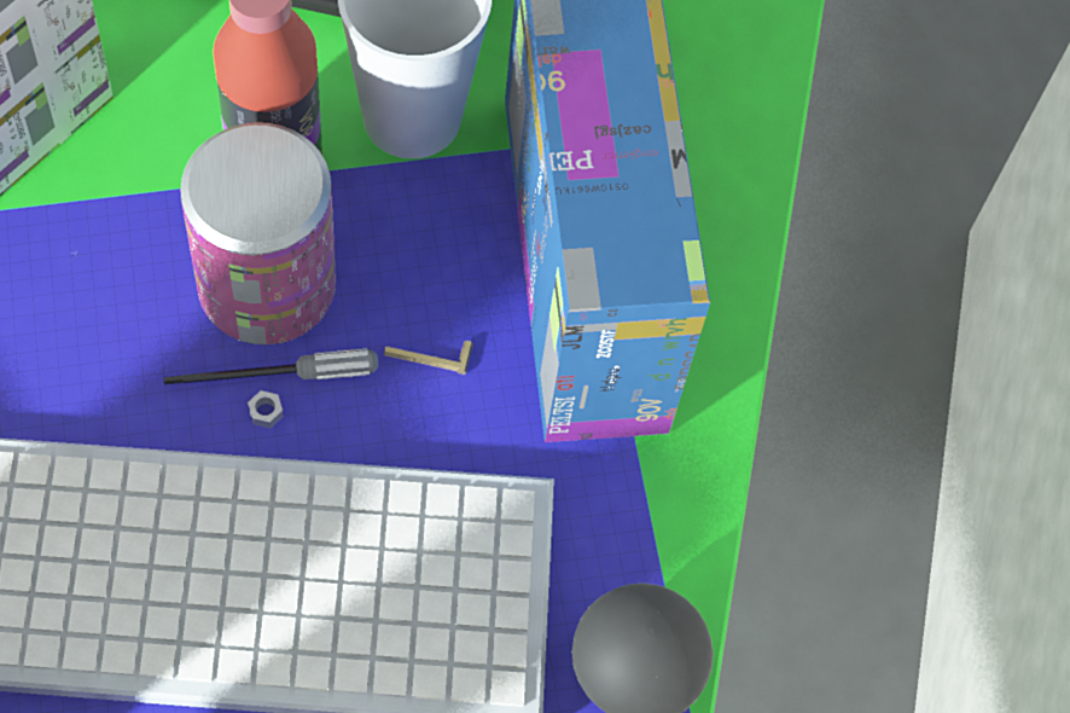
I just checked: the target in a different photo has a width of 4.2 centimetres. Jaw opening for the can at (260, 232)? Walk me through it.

Depth ≈ 102.1 cm
Opposite edges: (189, 236), (333, 230)
Apparent span = sqrt((333 - 189)^2 + (236 - 230)^2) = 144 px
Focal length ≈ 2080 px
Real span = depth * apparent span / focal length = 102.1 * 144 / 2080 = 7.1 cm
